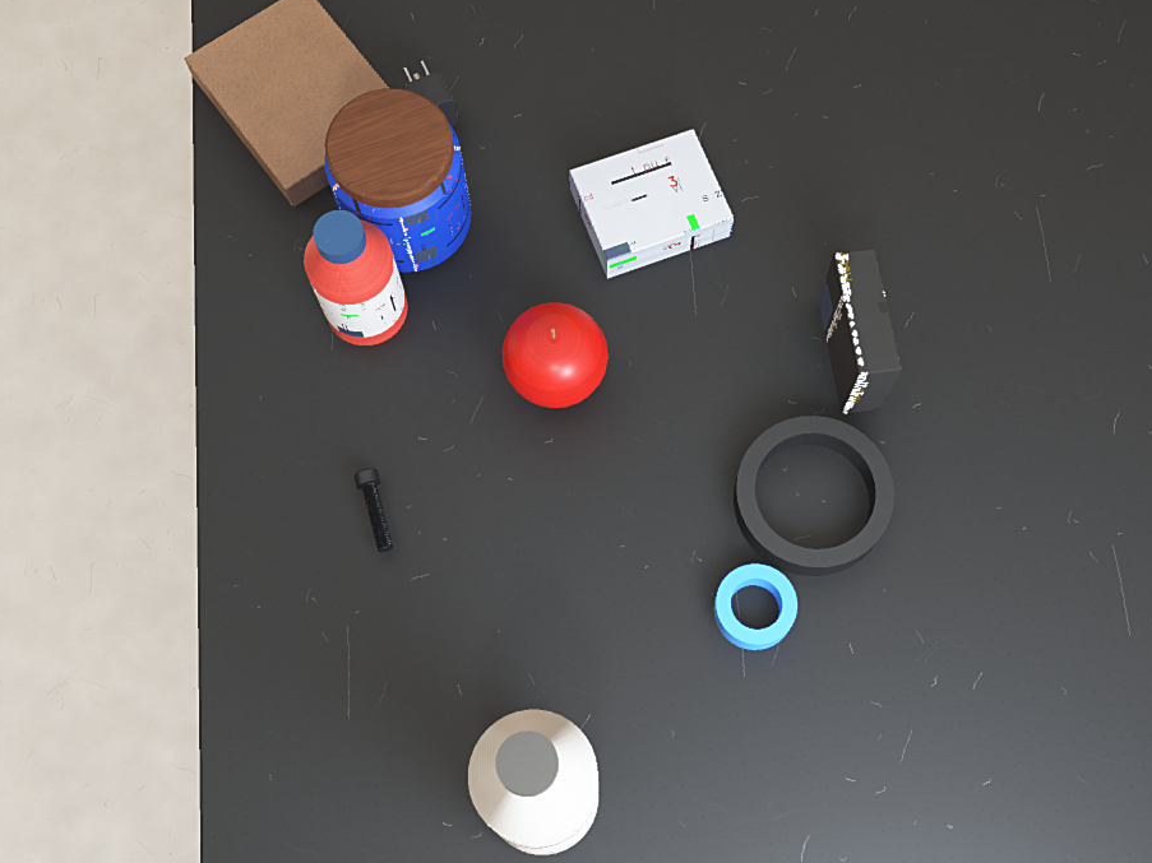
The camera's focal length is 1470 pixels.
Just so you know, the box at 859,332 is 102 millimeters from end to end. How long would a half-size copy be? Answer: 51 millimeters
